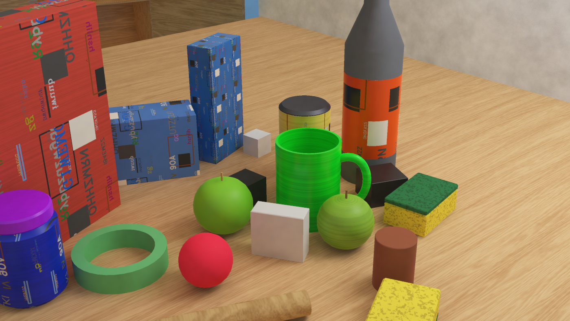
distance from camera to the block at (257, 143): 0.978 meters
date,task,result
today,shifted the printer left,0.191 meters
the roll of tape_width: 0.098 meters
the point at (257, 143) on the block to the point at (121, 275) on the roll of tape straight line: 0.351 meters
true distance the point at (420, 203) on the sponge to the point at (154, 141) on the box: 0.359 meters
